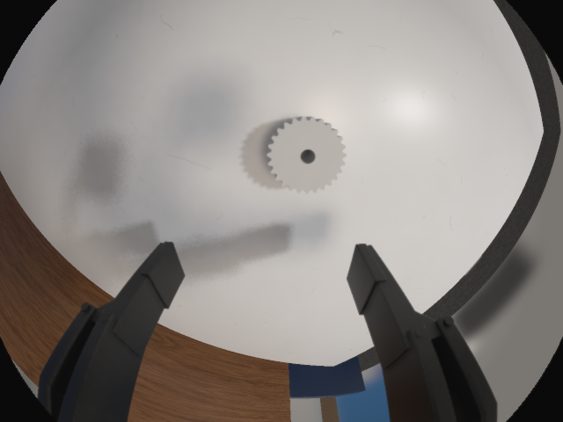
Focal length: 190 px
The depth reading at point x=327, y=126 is 0.089 meters.
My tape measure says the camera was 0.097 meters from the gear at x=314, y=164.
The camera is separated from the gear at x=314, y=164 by 0.097 meters.
